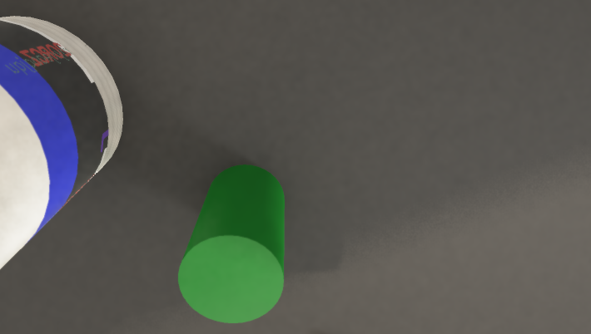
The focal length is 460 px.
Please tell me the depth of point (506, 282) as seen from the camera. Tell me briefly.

The distance between the lens and point (506, 282) is 19.9 centimeters.

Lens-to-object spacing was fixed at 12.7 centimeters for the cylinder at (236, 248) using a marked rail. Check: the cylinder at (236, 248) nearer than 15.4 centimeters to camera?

yes

